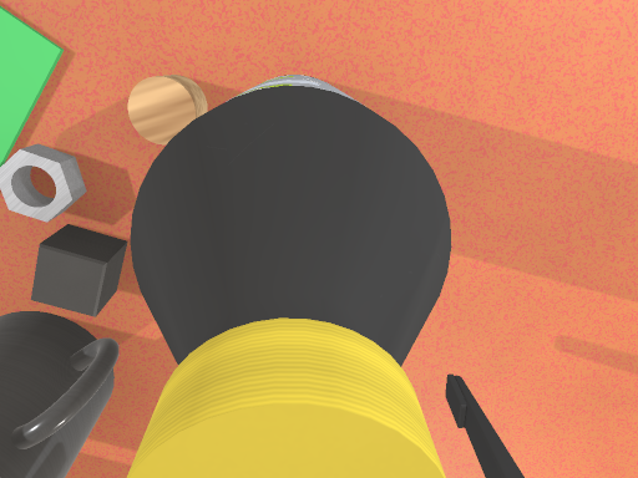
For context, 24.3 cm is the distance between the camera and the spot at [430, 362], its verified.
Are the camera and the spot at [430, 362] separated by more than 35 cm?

no

